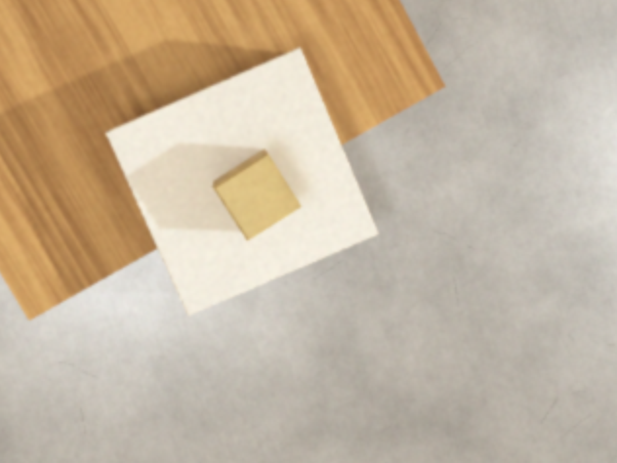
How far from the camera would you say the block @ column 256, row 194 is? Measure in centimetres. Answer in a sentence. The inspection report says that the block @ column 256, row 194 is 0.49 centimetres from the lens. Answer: I think there's been a mix-up: it looks like 39.2 centimetres, not 0.49 centimetres.
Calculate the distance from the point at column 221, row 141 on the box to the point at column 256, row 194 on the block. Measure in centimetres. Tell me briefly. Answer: approx 4.3 centimetres
